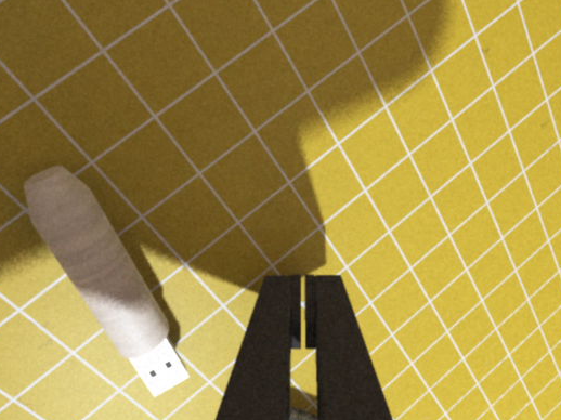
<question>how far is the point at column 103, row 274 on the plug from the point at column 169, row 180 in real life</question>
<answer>Roughly 2.3 cm in a straight line.</answer>
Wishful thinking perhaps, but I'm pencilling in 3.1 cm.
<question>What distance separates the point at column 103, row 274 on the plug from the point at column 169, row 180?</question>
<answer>Somewhere around 2.3 cm.</answer>
